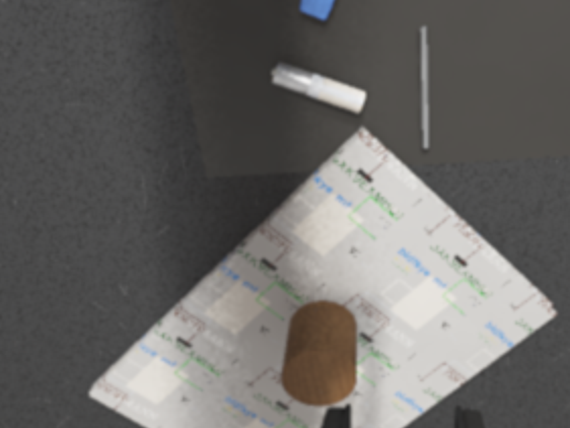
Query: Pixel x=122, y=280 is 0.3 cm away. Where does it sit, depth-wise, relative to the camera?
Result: That 0.3 cm doesn't fit this picture. I'd estimate 36.6 cm.
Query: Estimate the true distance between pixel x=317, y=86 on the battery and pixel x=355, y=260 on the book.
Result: Around 10.1 cm.
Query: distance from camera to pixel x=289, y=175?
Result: Around 32.3 cm.
